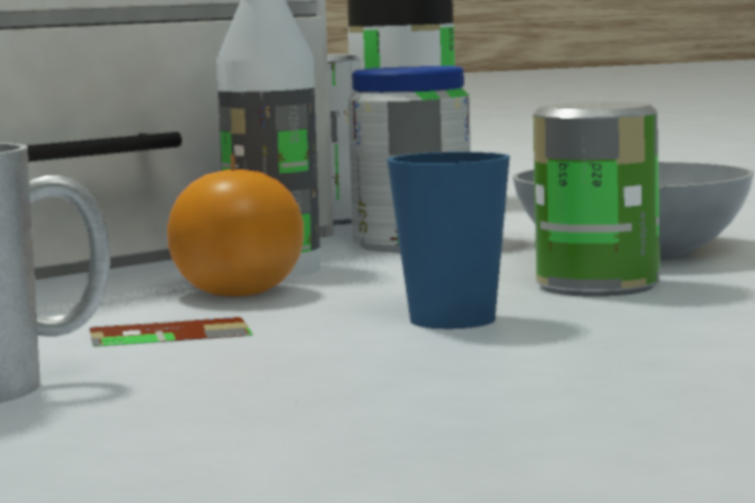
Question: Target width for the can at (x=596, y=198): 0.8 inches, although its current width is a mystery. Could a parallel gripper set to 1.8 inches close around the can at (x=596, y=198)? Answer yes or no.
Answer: no

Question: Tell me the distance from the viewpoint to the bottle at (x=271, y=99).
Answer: 42.1 inches

